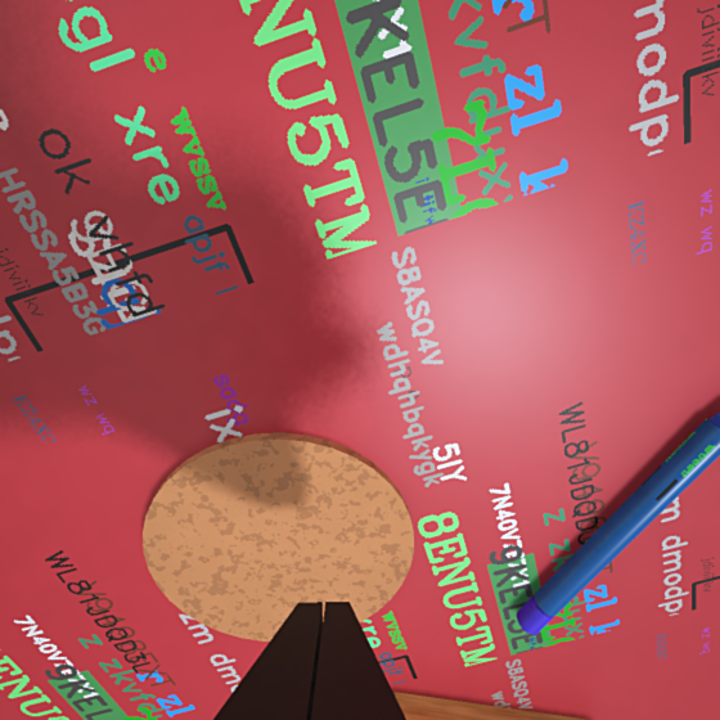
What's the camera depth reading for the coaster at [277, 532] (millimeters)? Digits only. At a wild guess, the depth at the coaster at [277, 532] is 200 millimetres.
171
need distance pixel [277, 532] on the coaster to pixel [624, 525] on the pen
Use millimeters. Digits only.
126
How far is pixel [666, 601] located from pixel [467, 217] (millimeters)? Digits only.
188
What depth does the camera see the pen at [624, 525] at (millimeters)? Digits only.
173
